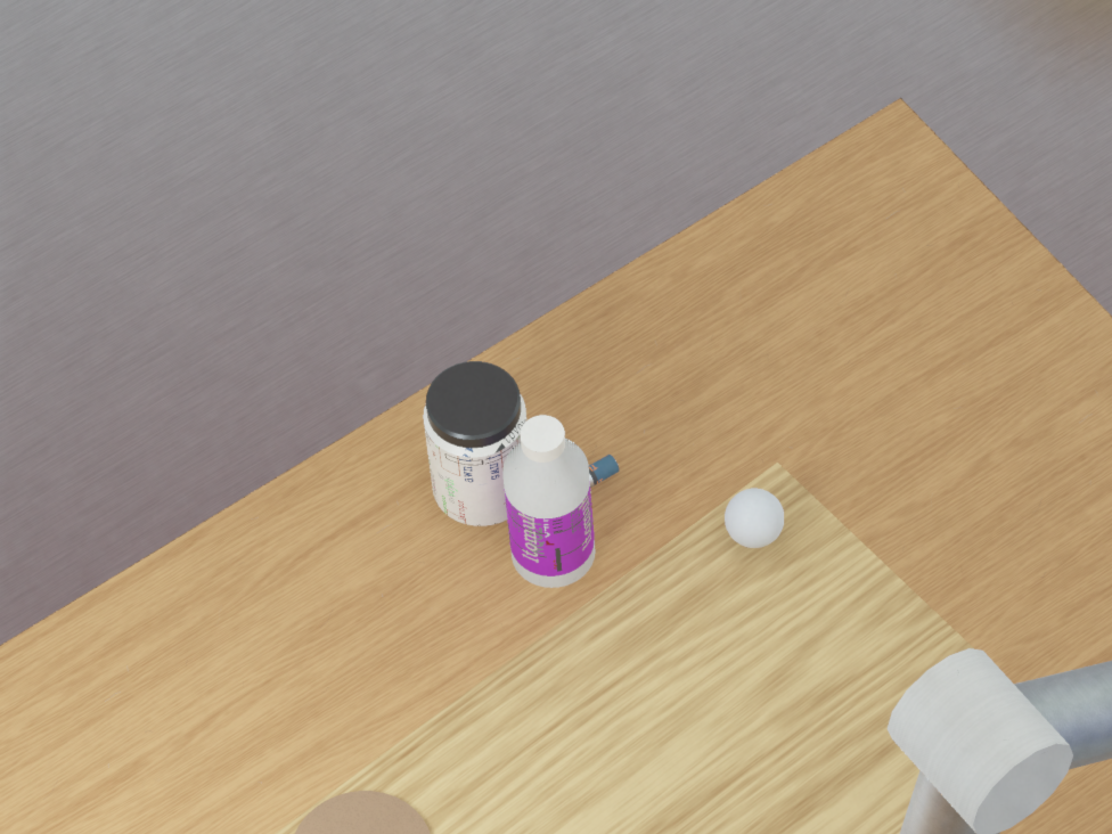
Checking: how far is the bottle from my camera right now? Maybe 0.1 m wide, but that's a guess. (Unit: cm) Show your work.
Physical span ≈ 5.8 cm
Edge pixels: (506, 505), (590, 497)
Span in pixels = √((590 − 506)² + (505 − 497)²) = 84 px
Focal length ≈ 4850 px
Depth = focal length × physical span ÷ span in pixels = 4850 × 5.8 ÷ 84 = 334.9 cm
